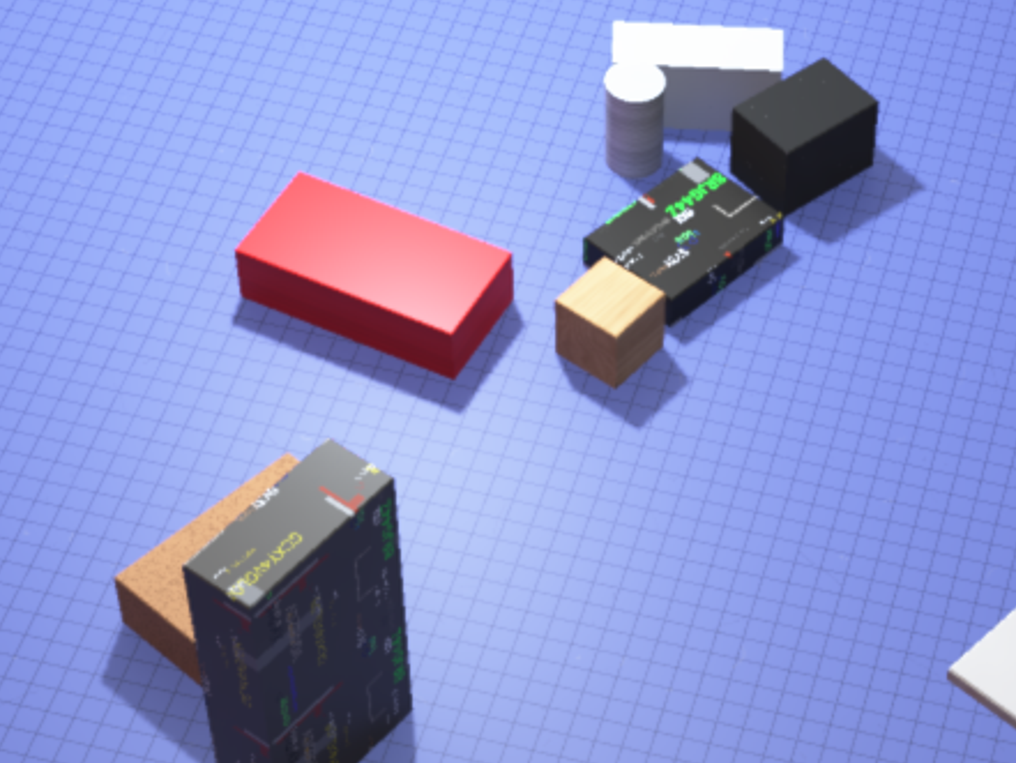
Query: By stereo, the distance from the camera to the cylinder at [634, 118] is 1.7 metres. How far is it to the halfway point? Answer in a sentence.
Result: It works out to 0.85 metres.
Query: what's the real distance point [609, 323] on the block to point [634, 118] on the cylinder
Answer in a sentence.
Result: In the real scene, point [609, 323] on the block and point [634, 118] on the cylinder are separated by 0.15 metres, point to point.
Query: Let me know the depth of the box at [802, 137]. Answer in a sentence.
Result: Along the camera's viewing axis, the box at [802, 137] is 1.7 metres out.
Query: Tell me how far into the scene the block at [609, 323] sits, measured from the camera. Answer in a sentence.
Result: The block at [609, 323] has a depth from the camera of 1.61 metres.
